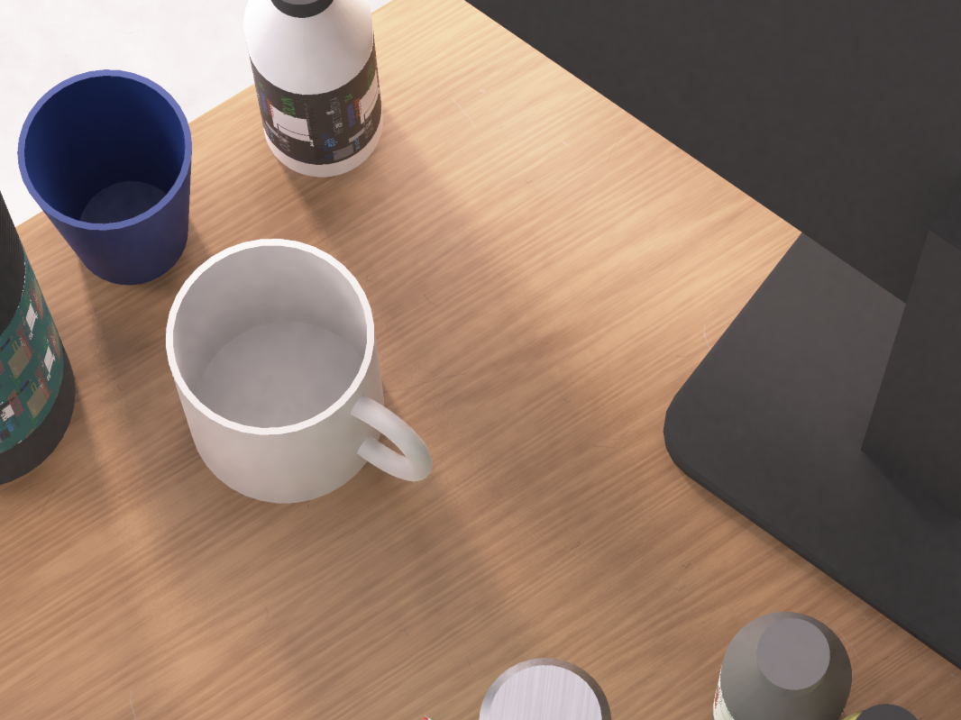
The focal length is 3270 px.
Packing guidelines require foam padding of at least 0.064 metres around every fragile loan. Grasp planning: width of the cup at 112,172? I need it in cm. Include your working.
Depth ~ 141.8 cm
Endpoints: (53, 223), (186, 120)
Size in the image = sqrt((186 - 53)**2 + (223 - 120)**2) = 168 px
True size = depth * size in the image / focal length = 141.8 * 168 / 3270 = 7.3 cm
